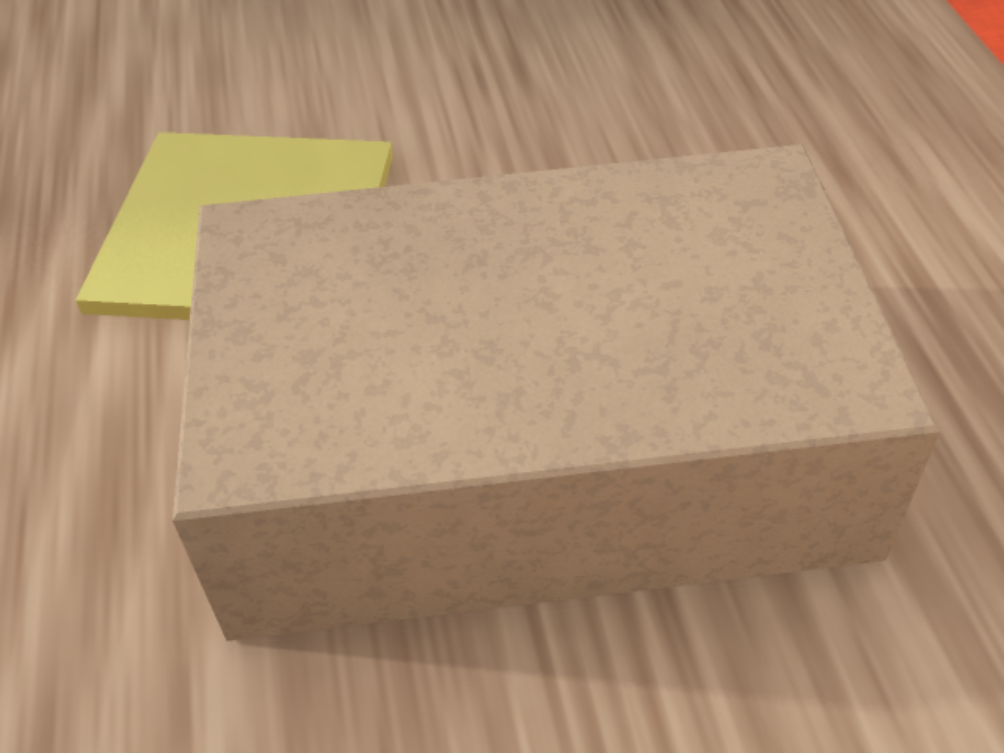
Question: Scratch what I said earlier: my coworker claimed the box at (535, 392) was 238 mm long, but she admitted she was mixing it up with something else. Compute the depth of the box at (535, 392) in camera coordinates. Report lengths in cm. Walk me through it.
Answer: Real size ≈ 11.3 cm
Edges: (180, 427), (895, 340)
Size in pixels = sqrt((895 - 180)^2 + (427 - 340)^2) = 720 px
Focal length ≈ 1130 px
Distance from the camera = focal length * real size / size in pixels = 1130 * 11.3 / 720 = 17.7 cm
